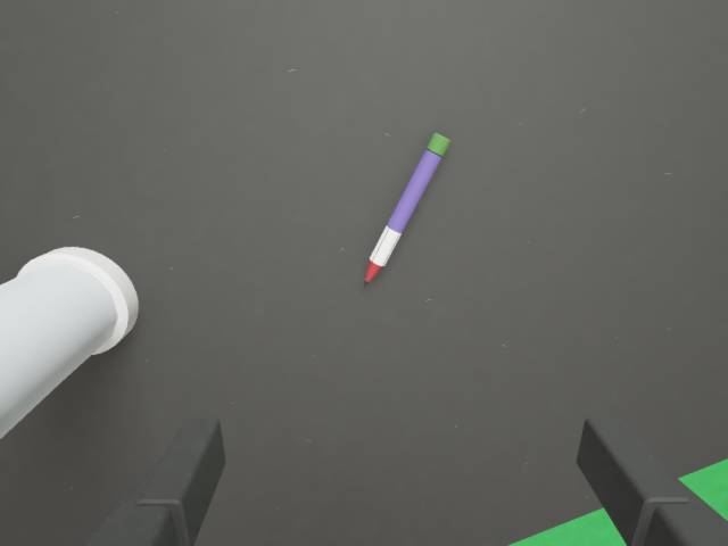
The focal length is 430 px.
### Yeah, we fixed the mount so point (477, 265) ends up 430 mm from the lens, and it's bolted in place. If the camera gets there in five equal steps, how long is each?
86 mm

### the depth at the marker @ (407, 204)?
393 mm

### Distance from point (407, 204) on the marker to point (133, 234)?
266 mm

